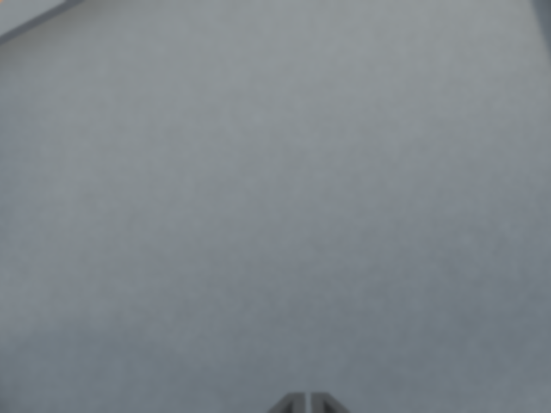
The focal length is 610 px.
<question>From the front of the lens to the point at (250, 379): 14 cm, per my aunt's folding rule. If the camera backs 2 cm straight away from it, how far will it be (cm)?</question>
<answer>16 cm</answer>
